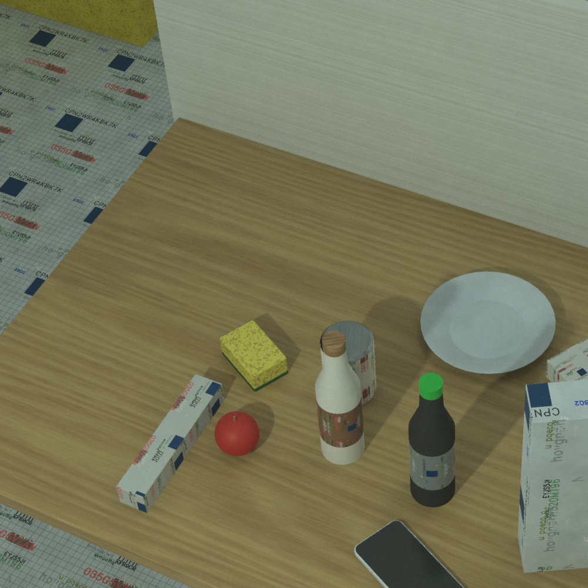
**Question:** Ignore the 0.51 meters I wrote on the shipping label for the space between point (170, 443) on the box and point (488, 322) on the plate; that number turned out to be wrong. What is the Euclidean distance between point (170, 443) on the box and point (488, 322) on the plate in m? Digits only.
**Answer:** 0.5

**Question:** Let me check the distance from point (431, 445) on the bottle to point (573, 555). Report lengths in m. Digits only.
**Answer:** 0.23

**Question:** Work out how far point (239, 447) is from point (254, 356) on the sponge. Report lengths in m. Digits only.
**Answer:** 0.16

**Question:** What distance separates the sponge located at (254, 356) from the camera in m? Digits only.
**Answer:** 2.32

